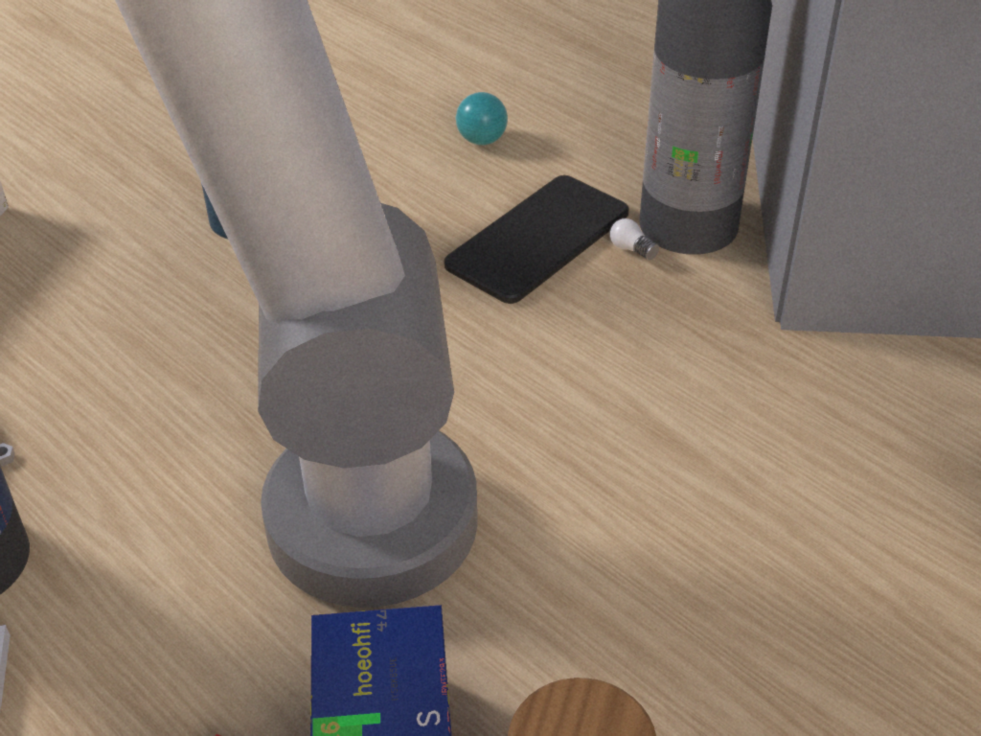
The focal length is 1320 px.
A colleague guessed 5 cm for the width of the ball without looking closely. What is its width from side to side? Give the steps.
Distance from the camera ≈ 107.2 cm
Opposite edges: (456, 118), (507, 118)
Size in pixels = 507 - 456 = 51 px
True size = distance from the camera · size in pixels / focal length = 107.2 · 51 / 1320 = 4.1 cm
